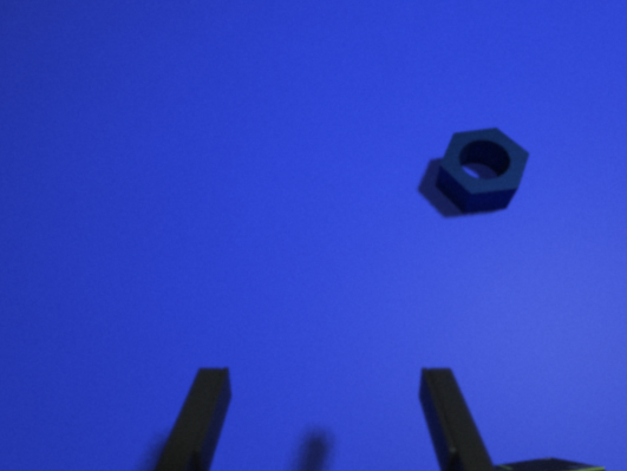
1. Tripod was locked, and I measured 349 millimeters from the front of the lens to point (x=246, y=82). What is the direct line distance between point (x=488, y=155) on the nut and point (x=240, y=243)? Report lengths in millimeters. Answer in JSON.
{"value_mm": 186}
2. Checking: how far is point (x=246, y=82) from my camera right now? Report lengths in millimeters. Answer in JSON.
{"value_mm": 349}
